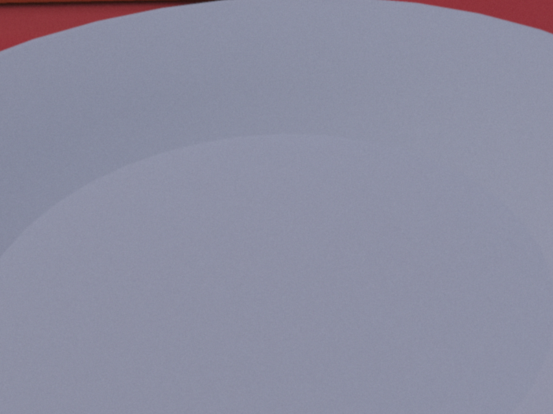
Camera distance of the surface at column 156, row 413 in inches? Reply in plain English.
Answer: The surface at column 156, row 413 is at a depth of 8.2 inches.
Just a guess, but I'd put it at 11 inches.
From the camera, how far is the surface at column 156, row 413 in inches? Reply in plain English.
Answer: The range from the camera to the surface at column 156, row 413 is 8.2 inches.
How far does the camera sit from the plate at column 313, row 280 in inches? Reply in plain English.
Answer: The plate at column 313, row 280 is at a depth of 9.4 inches.
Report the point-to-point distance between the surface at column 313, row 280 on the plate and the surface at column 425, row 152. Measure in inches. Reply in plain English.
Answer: Going straight from the surface at column 313, row 280 on the plate to the surface at column 425, row 152 covers 2.4 inches.
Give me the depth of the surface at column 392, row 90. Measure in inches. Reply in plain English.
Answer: Seen from the camera, the surface at column 392, row 90 lies at a depth of 11.7 inches.
